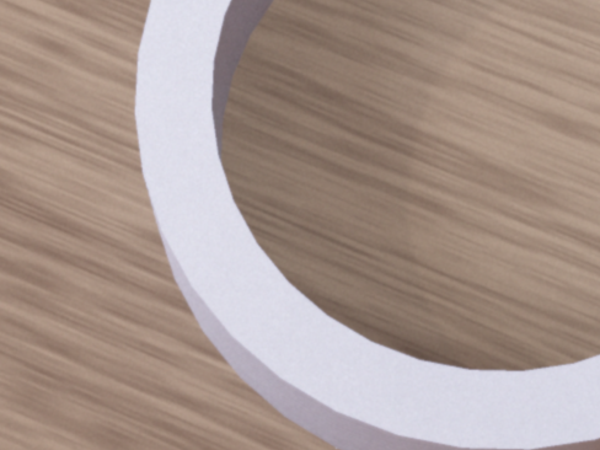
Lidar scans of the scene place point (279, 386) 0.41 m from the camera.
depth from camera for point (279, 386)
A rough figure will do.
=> 0.41 m.
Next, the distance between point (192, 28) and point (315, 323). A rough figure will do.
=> 0.05 m.
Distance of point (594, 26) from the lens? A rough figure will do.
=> 0.45 m.
